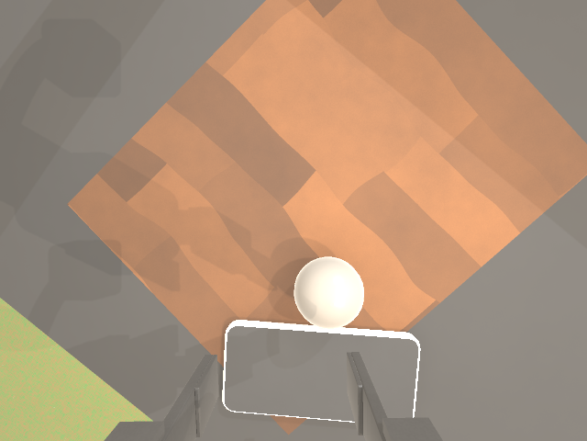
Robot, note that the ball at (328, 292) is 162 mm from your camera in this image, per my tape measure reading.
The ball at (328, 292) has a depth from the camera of 162 mm.
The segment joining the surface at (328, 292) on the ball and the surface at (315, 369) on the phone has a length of 86 mm.
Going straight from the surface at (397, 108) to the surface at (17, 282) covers 343 mm.
